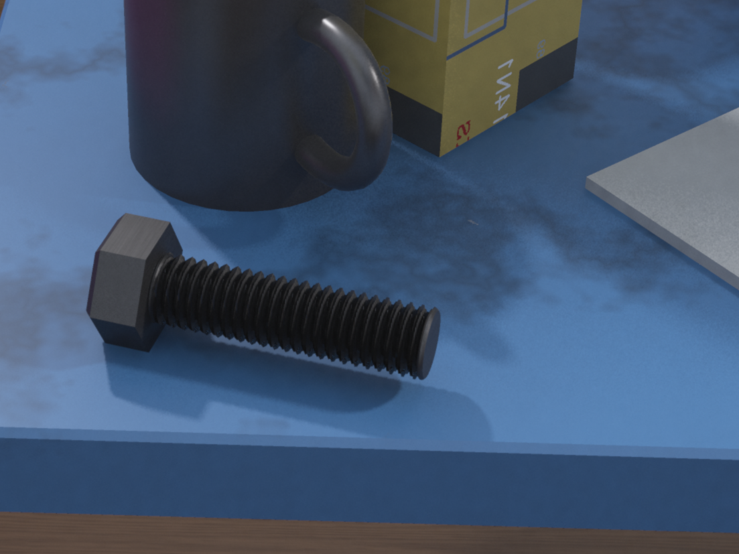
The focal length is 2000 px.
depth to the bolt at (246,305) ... 52.4 centimetres
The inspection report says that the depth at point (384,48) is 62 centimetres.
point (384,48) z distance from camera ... 62 centimetres
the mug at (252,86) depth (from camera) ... 57.2 centimetres
